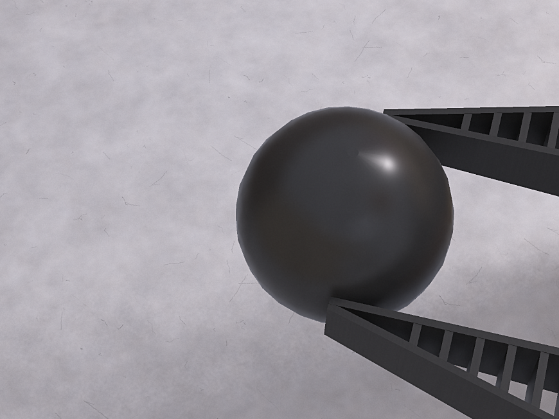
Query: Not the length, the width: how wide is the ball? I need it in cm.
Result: 6.4
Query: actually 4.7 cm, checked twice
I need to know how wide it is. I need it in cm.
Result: 4.7
